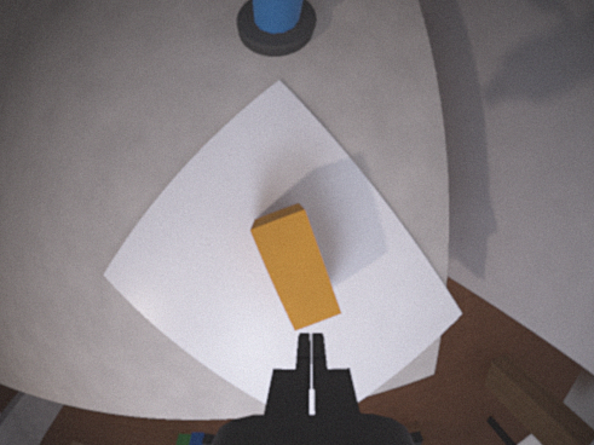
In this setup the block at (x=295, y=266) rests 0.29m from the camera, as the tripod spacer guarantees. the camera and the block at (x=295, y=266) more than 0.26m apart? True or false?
true
